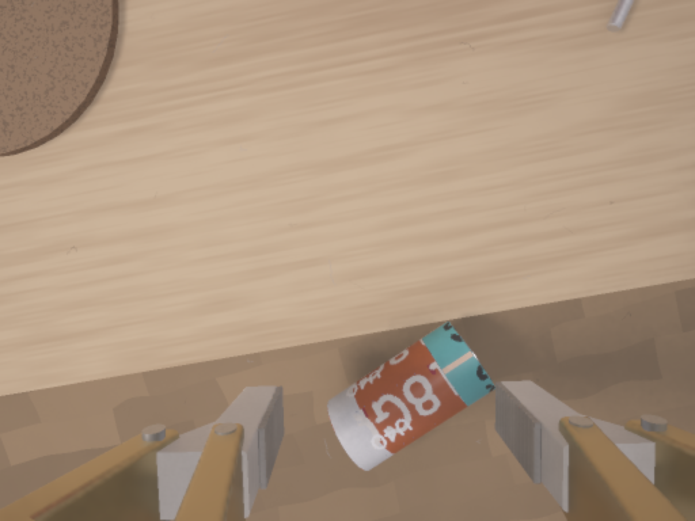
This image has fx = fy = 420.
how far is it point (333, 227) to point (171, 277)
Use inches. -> ~2.5in.
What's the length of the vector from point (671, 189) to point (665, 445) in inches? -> ~4in.
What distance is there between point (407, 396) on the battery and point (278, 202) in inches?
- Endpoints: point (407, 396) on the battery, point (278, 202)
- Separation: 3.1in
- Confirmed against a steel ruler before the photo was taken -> 3.1in.
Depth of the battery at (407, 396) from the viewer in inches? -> ~5.1in.
